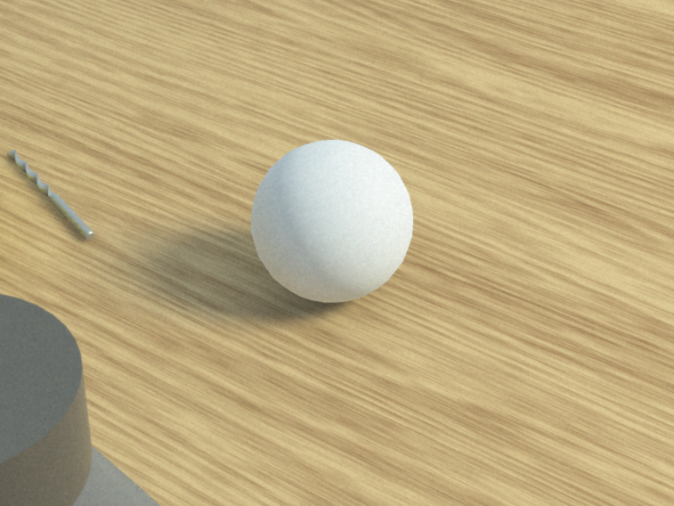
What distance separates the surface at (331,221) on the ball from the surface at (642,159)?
13.5cm
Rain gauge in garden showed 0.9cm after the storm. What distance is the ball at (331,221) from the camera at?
32.1cm
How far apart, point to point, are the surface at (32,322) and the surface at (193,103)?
29.2cm
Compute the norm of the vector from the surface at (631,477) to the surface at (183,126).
19cm
